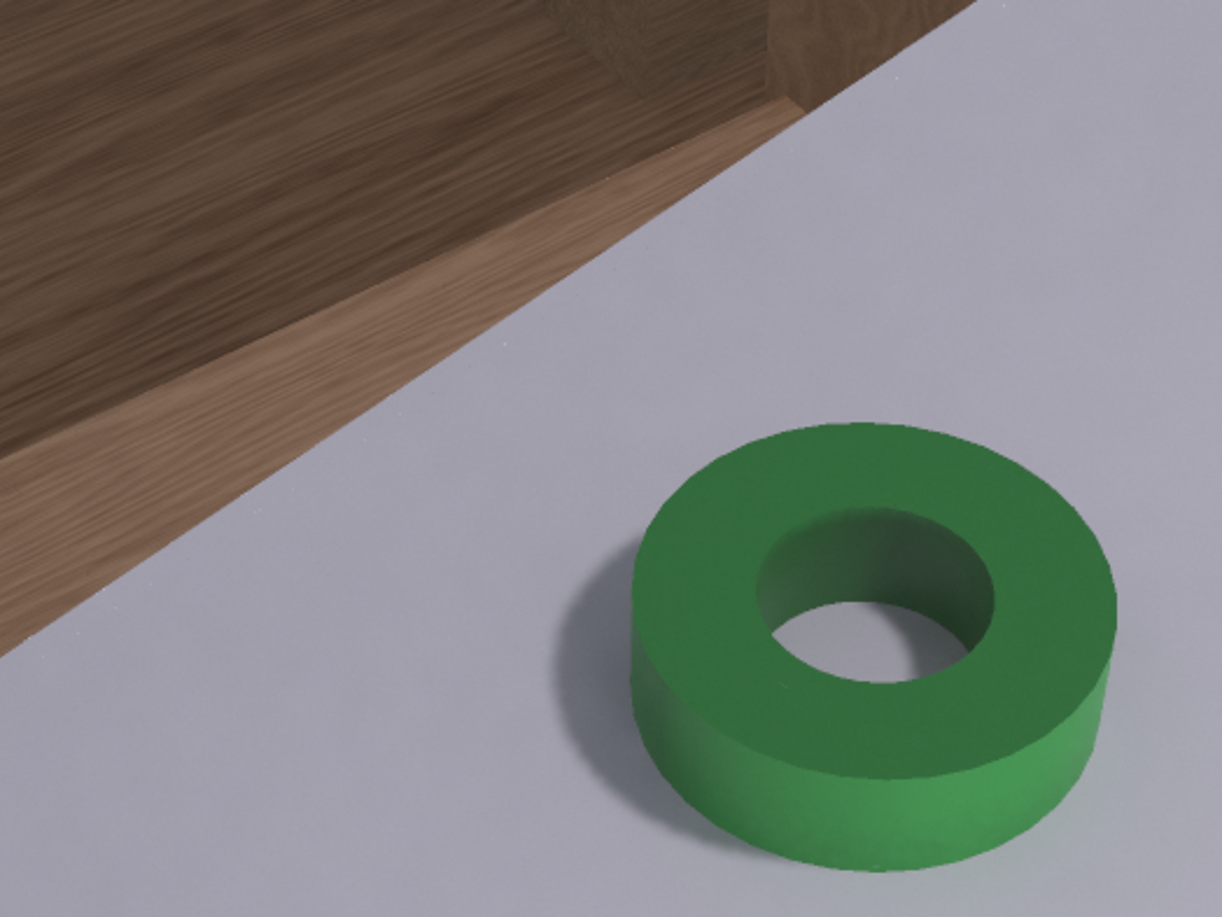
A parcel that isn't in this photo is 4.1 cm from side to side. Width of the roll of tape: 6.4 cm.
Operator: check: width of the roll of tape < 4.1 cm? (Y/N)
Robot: N
